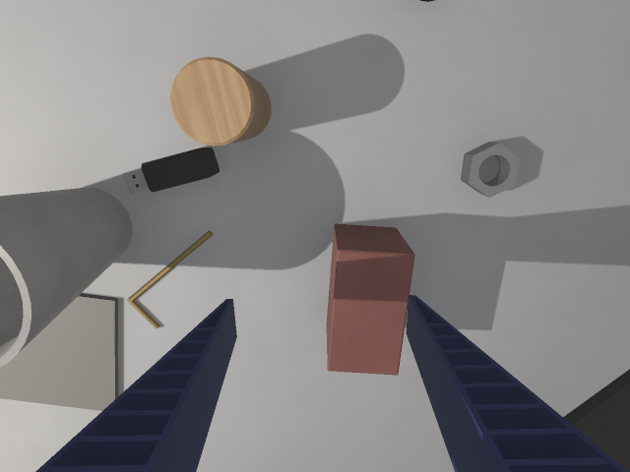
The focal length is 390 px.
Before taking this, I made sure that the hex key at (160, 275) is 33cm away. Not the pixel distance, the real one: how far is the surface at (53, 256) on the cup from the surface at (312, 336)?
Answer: 21cm
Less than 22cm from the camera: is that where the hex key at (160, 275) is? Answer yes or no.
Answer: no
